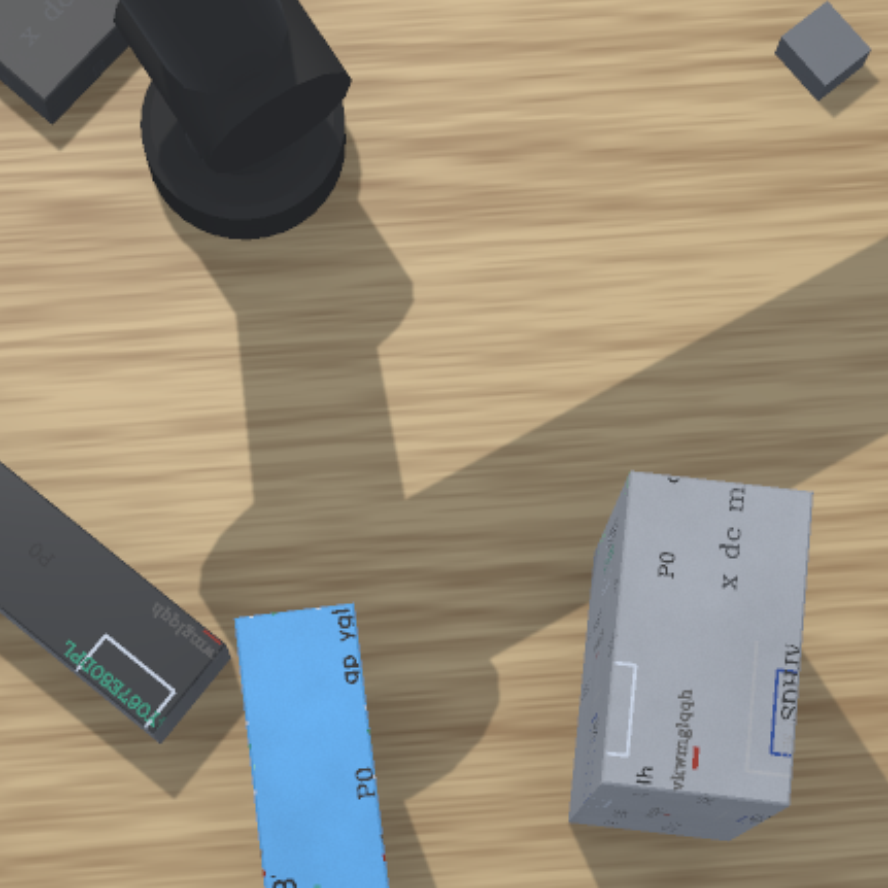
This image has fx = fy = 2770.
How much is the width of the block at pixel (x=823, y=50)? 28 mm
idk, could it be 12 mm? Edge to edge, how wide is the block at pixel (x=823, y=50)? 28 mm
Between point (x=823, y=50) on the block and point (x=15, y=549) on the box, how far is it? 361 mm
